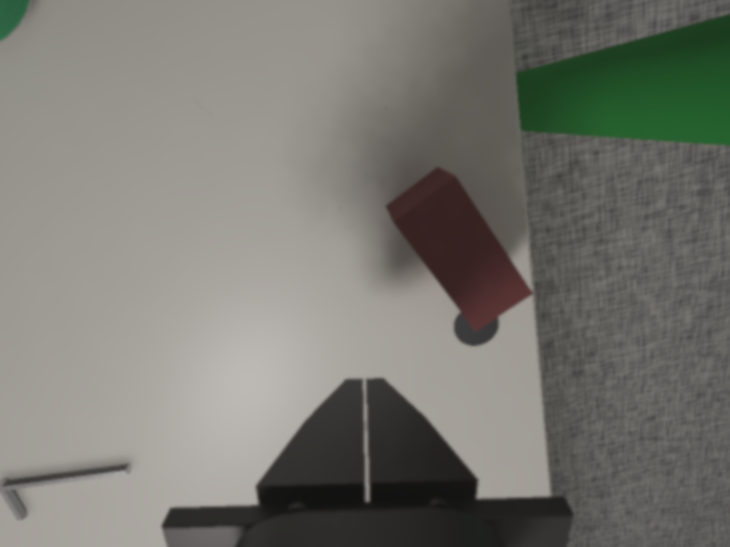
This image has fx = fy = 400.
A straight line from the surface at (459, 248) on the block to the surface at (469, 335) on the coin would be 66 millimetres long.
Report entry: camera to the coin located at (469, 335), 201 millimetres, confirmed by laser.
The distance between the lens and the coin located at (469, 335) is 201 millimetres.
